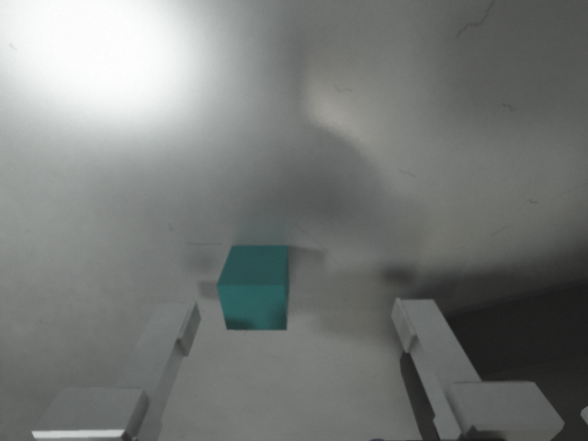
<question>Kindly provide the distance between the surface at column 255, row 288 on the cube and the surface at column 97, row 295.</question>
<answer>around 9.1 cm</answer>
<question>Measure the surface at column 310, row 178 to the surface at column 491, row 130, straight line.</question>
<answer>around 6 cm</answer>
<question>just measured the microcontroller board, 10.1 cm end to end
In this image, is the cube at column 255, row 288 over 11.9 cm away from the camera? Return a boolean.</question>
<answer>false</answer>
